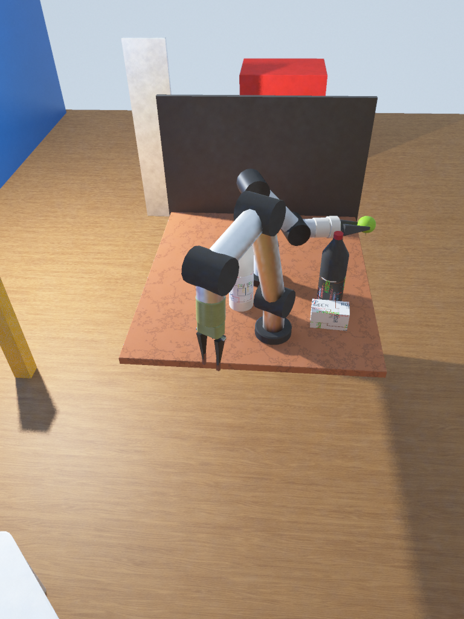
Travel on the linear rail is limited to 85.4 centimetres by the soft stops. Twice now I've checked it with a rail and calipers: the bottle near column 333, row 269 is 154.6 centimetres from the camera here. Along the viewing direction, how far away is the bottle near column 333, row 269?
It's 154.6 centimetres away.

